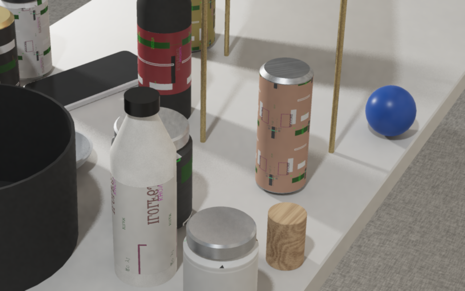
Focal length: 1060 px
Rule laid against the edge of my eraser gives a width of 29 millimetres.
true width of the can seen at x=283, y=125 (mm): 52
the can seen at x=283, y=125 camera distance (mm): 1042
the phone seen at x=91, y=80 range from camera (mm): 1272
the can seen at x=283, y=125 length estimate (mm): 140
